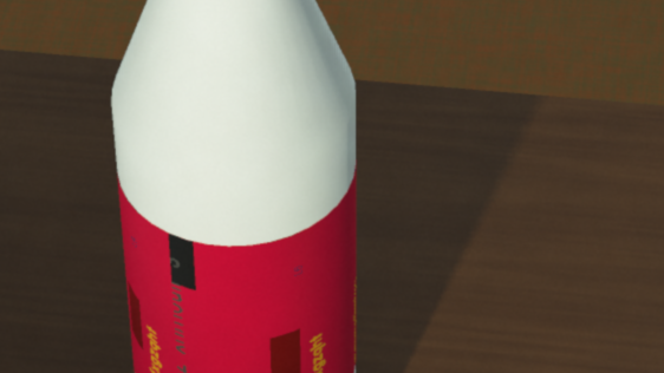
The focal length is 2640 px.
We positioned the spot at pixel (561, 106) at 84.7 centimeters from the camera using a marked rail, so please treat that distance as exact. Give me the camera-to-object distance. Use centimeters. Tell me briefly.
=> The camera is 84.7 centimeters from the spot at pixel (561, 106).
